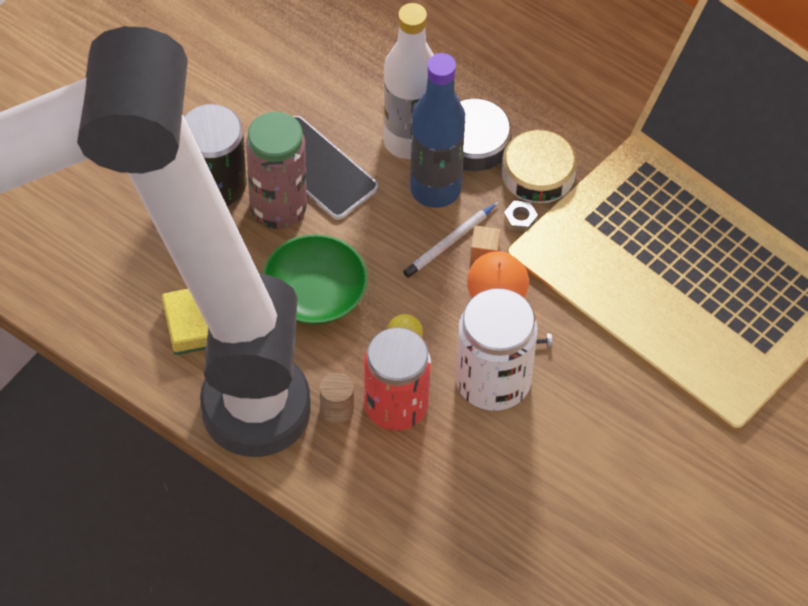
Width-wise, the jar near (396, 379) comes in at 0.07 m.
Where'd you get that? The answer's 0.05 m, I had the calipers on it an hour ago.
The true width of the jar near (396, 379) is 0.05 m.
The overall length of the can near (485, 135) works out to 0.06 m.
